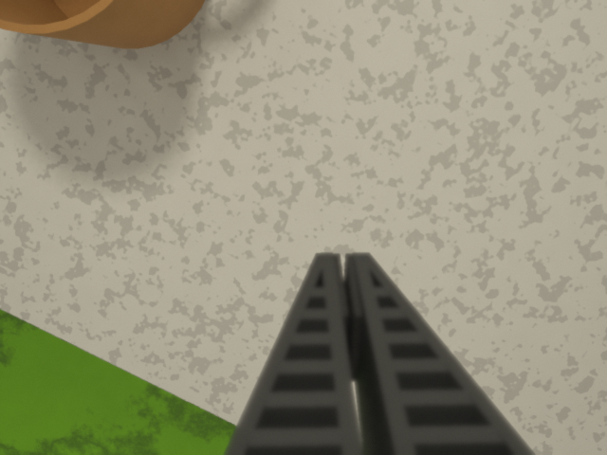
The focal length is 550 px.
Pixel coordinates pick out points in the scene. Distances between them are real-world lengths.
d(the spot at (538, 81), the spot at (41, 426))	49.4 inches
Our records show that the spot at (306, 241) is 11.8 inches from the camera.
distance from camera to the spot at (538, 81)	10.6 inches
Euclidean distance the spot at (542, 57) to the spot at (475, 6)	1.6 inches
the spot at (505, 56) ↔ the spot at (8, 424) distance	51 inches
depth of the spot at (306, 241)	11.8 inches
